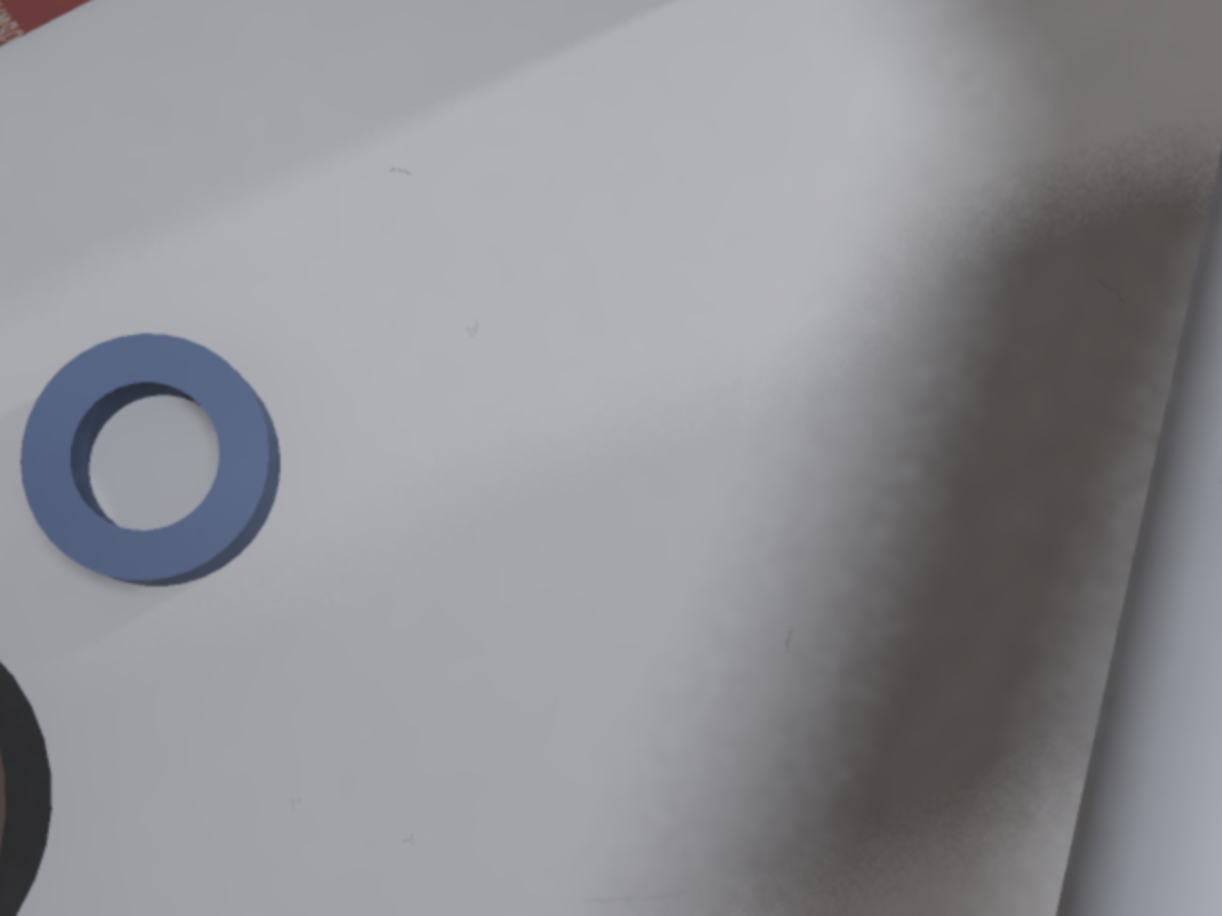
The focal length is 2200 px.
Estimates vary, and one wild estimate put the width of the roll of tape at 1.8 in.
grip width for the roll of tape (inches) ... 2.2
